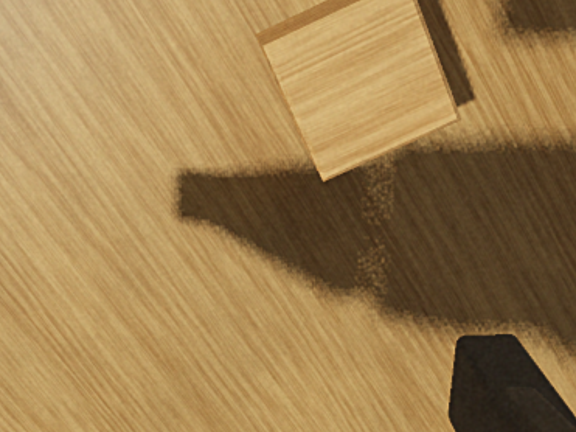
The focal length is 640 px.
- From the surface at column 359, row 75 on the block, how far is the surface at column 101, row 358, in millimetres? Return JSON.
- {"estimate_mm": 127}
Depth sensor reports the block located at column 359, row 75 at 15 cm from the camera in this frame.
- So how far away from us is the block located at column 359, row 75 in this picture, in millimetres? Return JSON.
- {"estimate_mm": 150}
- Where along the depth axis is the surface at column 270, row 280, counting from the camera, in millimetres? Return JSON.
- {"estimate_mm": 207}
